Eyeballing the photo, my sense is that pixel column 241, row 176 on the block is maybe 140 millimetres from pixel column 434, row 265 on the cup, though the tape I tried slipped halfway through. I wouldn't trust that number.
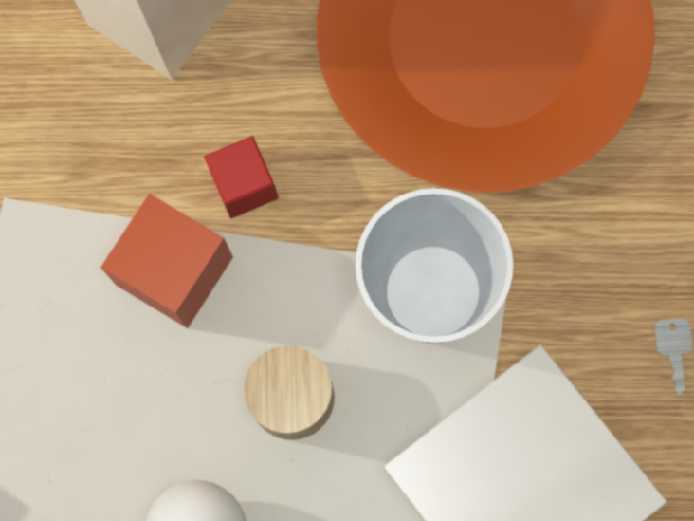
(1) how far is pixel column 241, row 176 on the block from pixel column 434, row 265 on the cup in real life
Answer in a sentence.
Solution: The straight-line distance between pixel column 434, row 265 on the cup and pixel column 241, row 176 on the block is 125 millimetres.
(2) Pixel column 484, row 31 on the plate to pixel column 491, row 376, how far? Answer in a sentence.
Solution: The straight-line distance between pixel column 484, row 31 on the plate and pixel column 491, row 376 is 213 millimetres.
